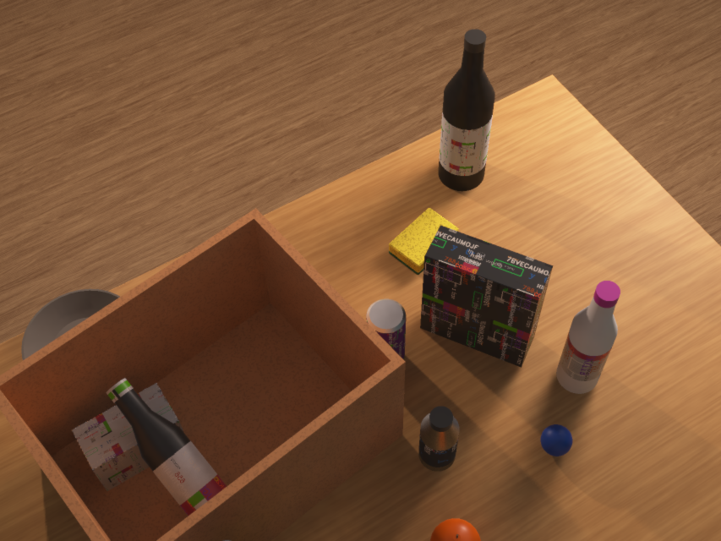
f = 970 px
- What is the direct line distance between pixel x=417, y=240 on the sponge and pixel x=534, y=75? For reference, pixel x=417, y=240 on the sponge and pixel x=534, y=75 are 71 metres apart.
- I think there's been a mix-up: it looks like 1.42 metres, not 71 metres.
